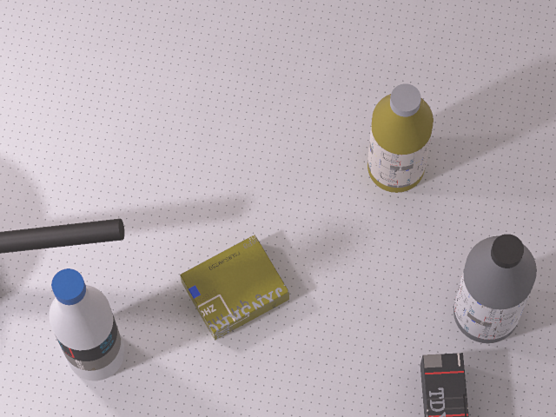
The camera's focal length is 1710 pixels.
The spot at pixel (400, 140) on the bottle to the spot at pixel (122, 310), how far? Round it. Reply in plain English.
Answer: My estimate is 0.3 m.
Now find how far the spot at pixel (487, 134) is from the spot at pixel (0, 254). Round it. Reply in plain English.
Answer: I'd say 0.5 m.
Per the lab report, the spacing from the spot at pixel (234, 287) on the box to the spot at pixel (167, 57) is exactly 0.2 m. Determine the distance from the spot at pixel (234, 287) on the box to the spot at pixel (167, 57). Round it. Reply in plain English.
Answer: I get 0.2 m.
